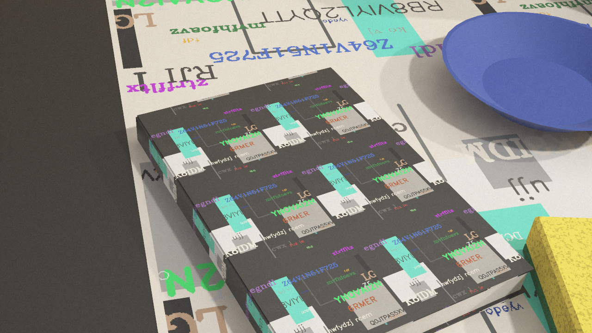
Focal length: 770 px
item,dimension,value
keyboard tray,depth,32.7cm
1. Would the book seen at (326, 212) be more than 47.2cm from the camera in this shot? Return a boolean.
false
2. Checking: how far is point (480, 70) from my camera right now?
55.4cm
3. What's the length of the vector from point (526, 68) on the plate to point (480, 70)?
3.7cm
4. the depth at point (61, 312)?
37cm
